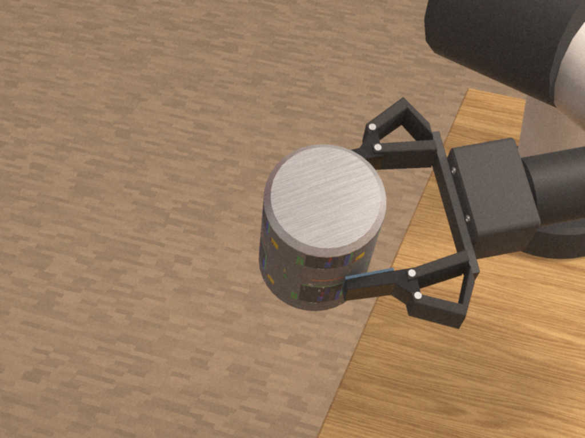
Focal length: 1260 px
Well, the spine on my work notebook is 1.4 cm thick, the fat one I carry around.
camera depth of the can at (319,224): 74.8 cm
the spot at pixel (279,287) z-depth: 82.1 cm
